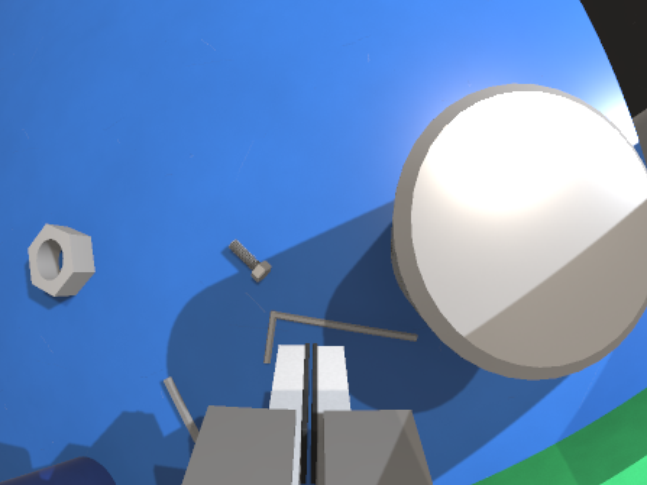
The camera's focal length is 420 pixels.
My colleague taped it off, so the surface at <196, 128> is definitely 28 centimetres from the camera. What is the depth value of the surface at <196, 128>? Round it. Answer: 28 centimetres.
